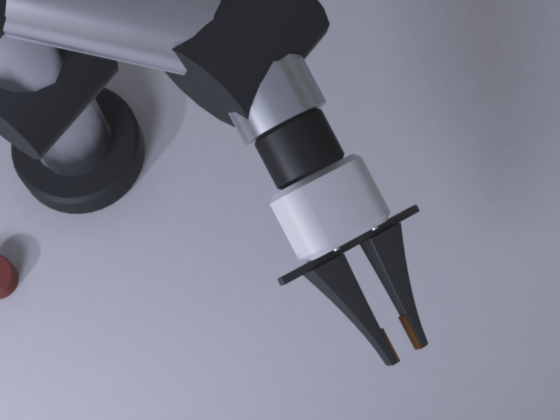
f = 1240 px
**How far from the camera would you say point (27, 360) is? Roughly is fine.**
108 cm

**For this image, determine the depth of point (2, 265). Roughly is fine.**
108 cm

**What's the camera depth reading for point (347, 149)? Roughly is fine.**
112 cm

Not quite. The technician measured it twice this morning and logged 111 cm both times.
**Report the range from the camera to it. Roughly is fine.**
111 cm

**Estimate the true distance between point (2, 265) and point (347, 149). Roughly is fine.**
32 cm

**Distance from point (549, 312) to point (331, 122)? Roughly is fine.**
26 cm

